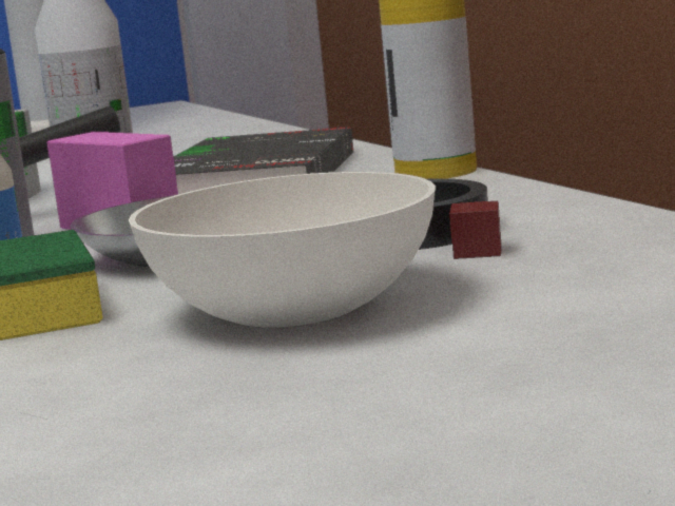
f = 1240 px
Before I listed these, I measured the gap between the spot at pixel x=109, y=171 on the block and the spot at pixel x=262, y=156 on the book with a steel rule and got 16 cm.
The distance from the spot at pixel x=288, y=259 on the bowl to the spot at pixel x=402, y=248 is 5.3 cm.
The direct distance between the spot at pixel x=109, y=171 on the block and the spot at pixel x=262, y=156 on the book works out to 16 cm.
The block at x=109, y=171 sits 75.1 cm from the camera.
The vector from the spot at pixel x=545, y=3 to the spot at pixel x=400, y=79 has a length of 34.7 cm.
